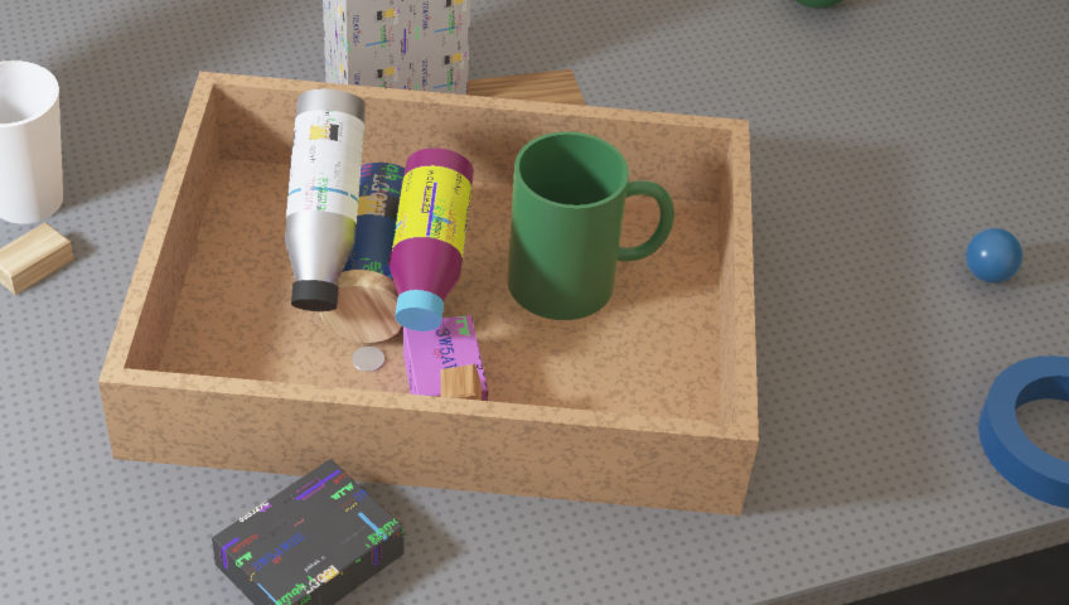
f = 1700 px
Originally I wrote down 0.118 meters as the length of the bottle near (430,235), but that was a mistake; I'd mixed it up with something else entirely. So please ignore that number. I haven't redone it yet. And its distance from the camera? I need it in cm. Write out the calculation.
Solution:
Physical size ~ 12.6 cm
Endpoints: (416, 330), (443, 148)
Apparent size = sqrt((443 - 416)**2 + (330 - 148)**2) = 184 px
Depth = focal length * physical size / apparent size = 1700 * 12.6 / 184 = 116.4 cm
